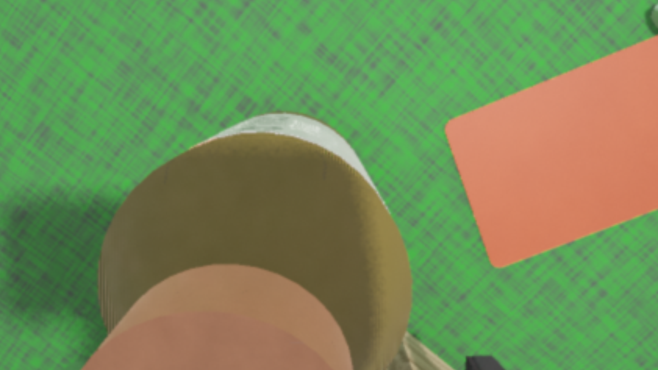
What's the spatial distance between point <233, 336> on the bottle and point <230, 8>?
Around 136 mm.

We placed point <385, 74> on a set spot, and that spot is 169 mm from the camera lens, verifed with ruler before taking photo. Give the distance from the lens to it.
169 mm.

